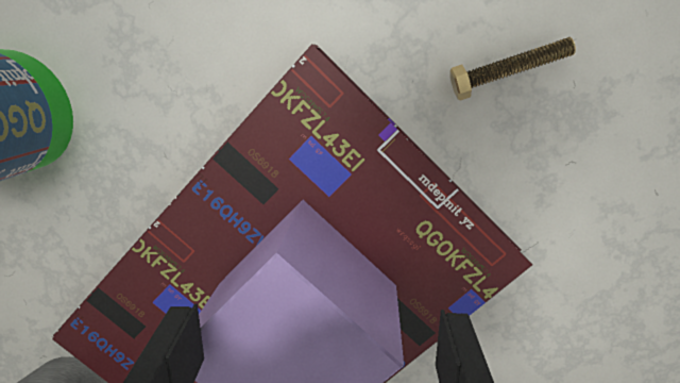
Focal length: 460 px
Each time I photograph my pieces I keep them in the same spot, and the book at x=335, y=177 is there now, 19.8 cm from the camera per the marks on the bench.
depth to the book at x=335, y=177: 19.8 cm.
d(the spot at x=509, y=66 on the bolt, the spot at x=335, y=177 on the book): 8.6 cm.
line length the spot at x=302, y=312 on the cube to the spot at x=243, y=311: 2 cm.
